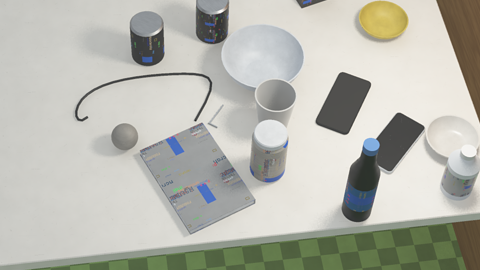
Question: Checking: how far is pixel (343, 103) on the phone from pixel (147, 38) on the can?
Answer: 0.45 m

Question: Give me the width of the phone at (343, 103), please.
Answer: 0.08 m

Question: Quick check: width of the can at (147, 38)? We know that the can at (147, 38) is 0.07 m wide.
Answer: 0.07 m

